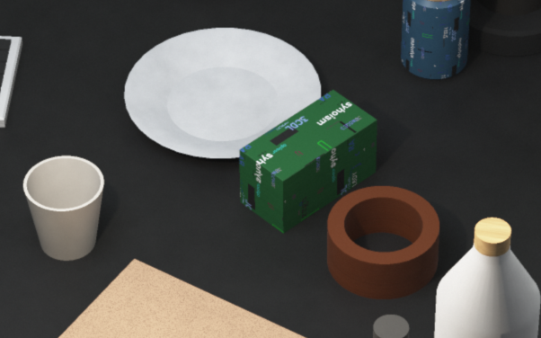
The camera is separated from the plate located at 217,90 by 2.9m.
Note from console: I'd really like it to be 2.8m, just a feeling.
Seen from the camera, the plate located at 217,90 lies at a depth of 2.9m.
